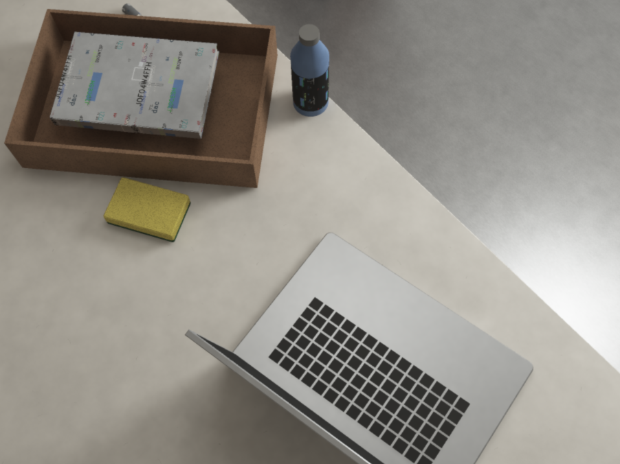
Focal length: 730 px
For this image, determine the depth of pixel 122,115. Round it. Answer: Approx. 114 cm
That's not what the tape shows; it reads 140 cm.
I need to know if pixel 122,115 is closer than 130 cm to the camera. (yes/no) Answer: No
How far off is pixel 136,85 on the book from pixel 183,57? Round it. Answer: Approx. 11 cm
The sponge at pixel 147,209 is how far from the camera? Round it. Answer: Approx. 138 cm
